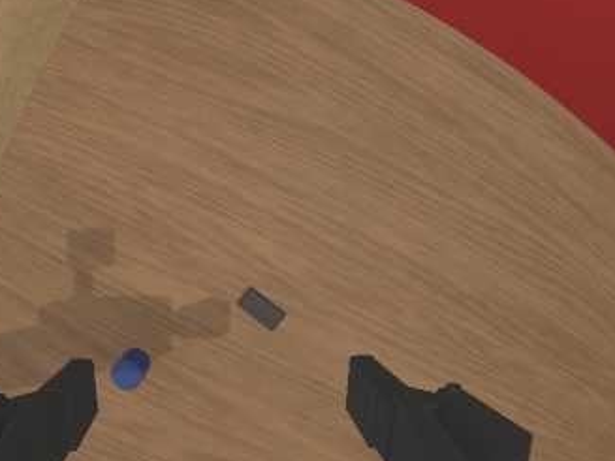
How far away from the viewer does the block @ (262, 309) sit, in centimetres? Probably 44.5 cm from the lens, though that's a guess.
36.9 cm

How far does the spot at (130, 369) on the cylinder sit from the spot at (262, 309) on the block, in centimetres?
12.1 cm

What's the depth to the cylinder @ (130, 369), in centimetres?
33.2 cm

